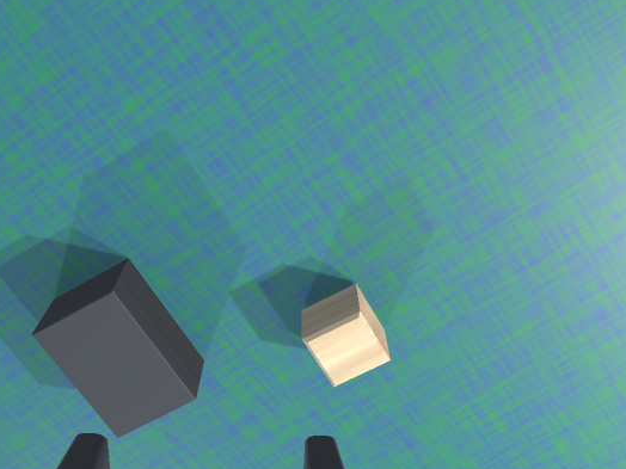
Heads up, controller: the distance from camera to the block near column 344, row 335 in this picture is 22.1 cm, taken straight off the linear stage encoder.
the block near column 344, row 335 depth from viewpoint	22.1 cm
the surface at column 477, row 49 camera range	20.7 cm
